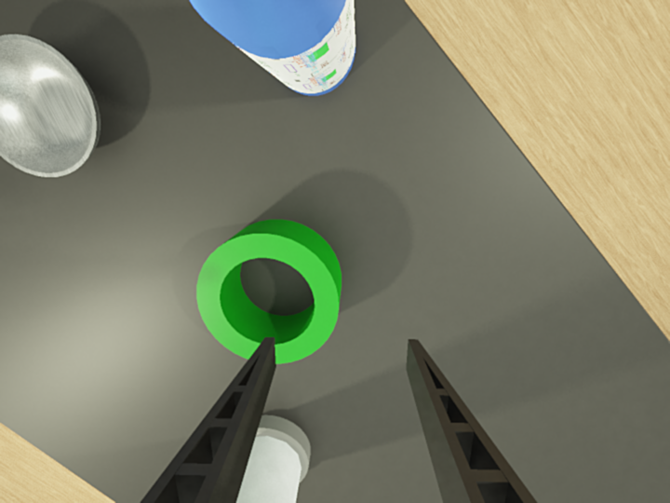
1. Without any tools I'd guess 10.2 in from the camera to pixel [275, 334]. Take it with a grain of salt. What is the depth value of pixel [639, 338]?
11.9 in
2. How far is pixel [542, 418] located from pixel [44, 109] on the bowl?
21 in
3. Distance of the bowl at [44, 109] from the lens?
10.6 in
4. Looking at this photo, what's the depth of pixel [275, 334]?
11.3 in
